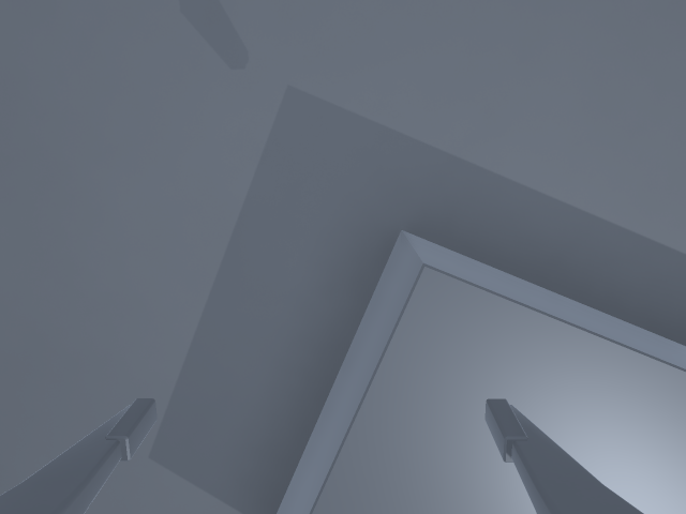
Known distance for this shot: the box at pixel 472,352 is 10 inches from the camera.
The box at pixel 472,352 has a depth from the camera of 10 inches.
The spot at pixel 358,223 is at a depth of 13.1 inches.
